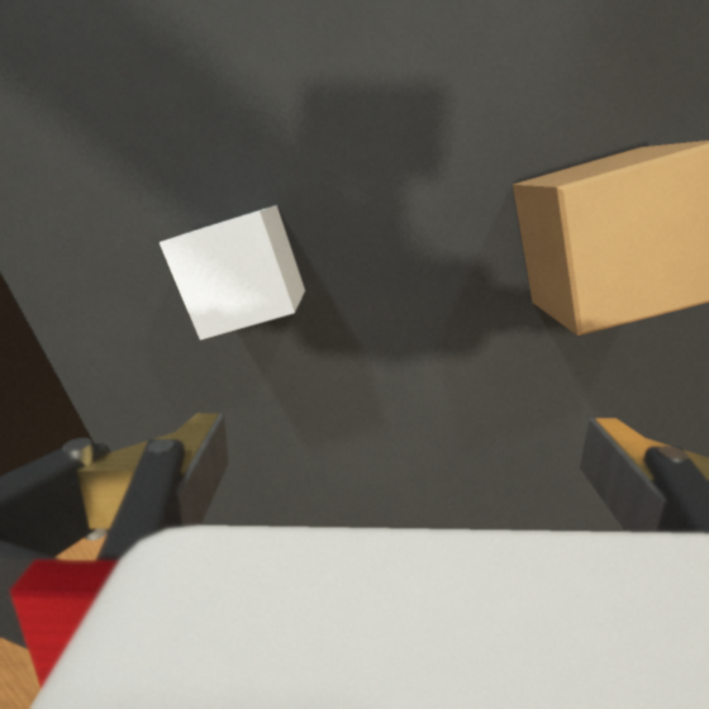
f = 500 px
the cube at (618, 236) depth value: 153 mm
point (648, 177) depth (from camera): 147 mm
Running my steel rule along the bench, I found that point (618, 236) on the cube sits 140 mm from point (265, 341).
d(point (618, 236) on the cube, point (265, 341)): 140 mm
